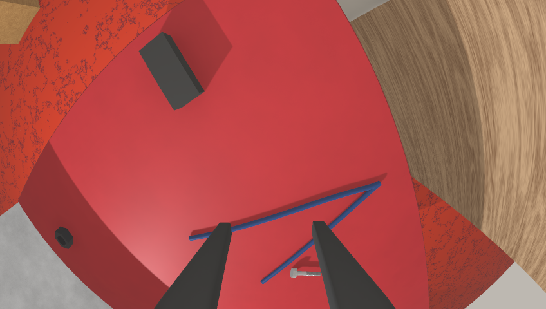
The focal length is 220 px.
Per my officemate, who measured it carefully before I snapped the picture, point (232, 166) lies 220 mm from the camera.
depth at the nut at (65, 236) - 228 mm
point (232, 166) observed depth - 220 mm
